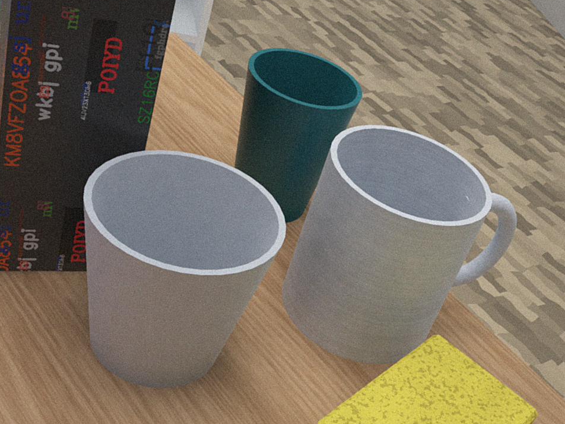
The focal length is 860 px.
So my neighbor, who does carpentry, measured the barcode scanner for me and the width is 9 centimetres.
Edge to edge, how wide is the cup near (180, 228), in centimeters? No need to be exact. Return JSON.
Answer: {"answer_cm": 8}
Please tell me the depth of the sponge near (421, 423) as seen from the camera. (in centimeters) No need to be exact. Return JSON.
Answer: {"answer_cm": 36}
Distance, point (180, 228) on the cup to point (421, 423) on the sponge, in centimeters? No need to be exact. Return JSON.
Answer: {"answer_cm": 14}
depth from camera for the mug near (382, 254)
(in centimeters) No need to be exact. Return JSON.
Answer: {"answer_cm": 39}
